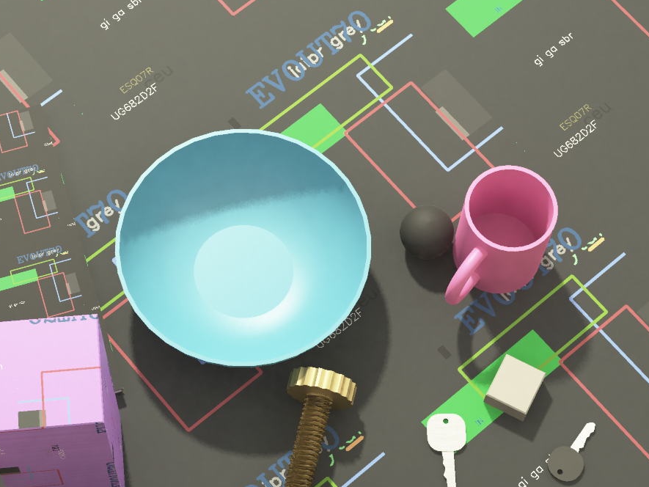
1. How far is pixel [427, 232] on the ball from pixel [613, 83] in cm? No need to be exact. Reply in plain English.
Measured point to point, pixel [427, 232] on the ball and pixel [613, 83] are 21 cm apart.
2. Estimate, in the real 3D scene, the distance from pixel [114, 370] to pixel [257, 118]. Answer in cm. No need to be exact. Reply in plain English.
The Euclidean distance from pixel [114, 370] to pixel [257, 118] measures 23 cm.
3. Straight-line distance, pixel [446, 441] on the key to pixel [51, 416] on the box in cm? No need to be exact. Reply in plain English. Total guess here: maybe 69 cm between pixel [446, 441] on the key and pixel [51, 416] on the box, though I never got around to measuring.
Measured in 3D, the distance from pixel [446, 441] on the key to pixel [51, 416] on the box is 34 cm.
